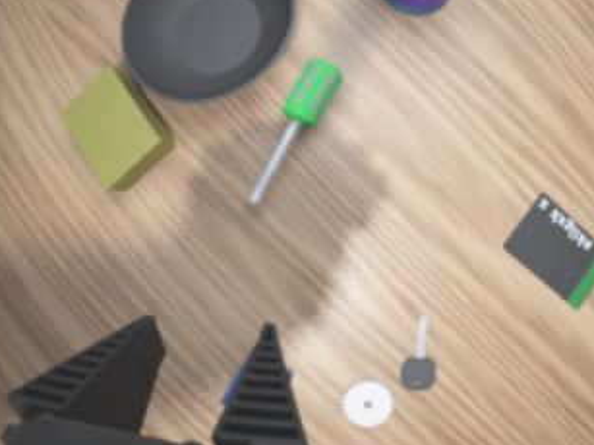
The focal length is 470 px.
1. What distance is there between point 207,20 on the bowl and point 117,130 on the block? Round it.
roughly 0.11 meters
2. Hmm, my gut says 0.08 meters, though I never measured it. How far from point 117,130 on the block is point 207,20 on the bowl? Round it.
roughly 0.11 meters
